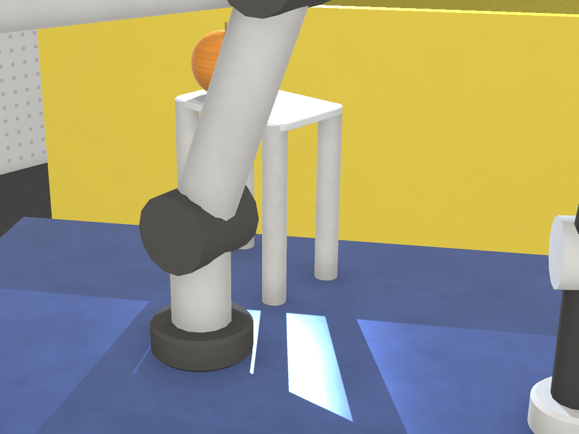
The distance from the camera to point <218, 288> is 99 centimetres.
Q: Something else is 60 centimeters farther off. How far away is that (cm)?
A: Going by the figure you gave, it's 159 centimeters.
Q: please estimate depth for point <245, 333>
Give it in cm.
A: 100.5 centimeters from the camera.
